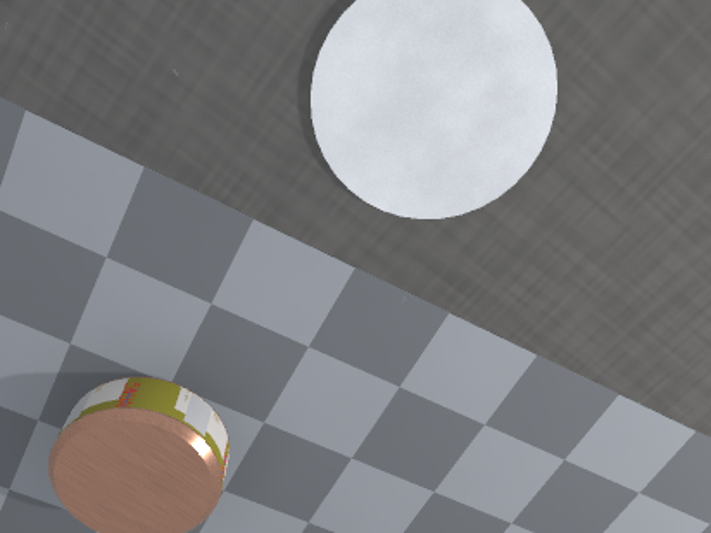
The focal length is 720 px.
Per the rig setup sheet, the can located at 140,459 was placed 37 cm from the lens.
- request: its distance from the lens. The range from the camera to the can located at 140,459 is 37 cm.
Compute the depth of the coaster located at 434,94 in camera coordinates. Seen from the camera, the coaster located at 434,94 lies at a depth of 33 cm.
